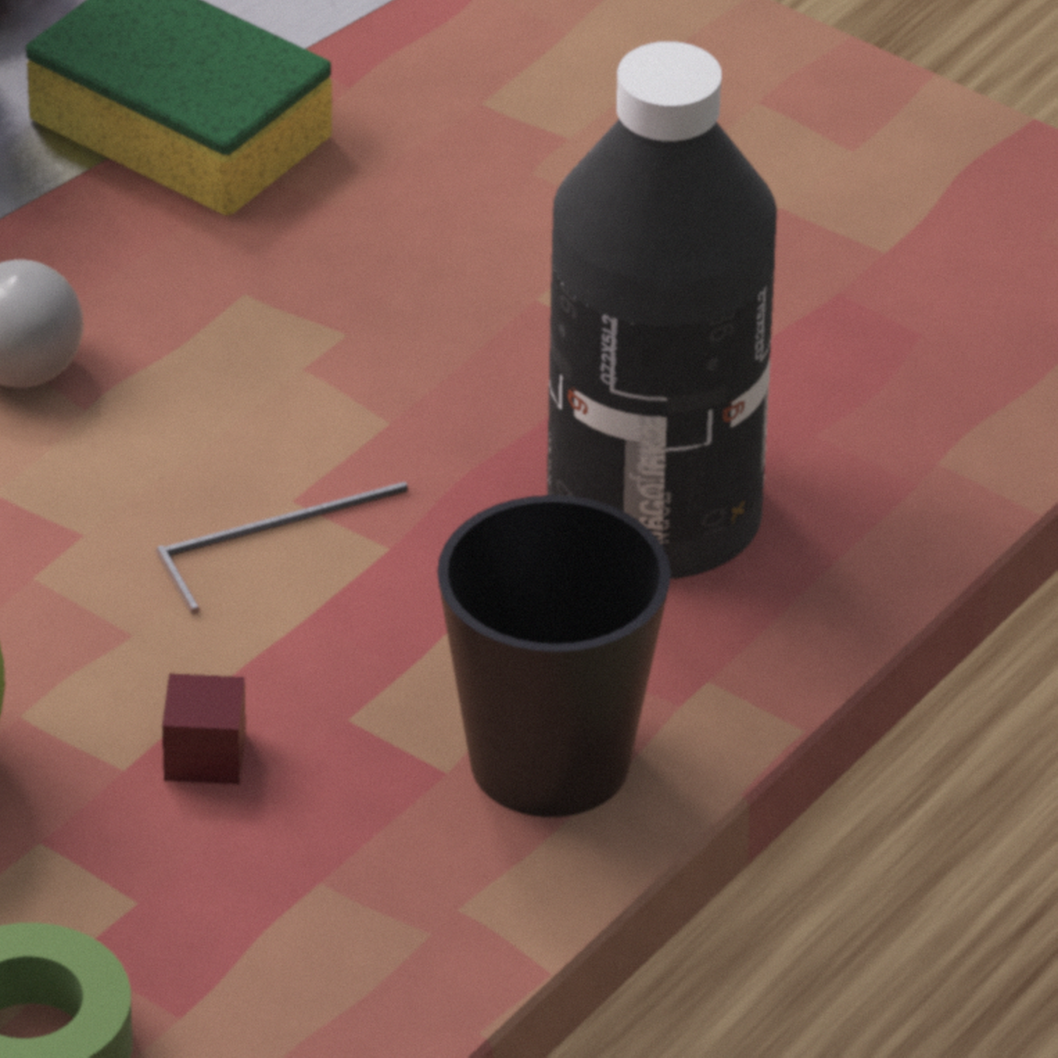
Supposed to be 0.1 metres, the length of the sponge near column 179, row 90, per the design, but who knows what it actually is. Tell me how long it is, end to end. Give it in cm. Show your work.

Depth ≈ 212.0 cm
Endpoints: (51, 26), (308, 153)
Size in pixels = √((308 - 51)² + (153 - 26)²) = 287 px
Focal length ≈ 6490 px
True size = depth × size in pixels / focal length = 212.0 × 287 / 6490 = 9.4 cm
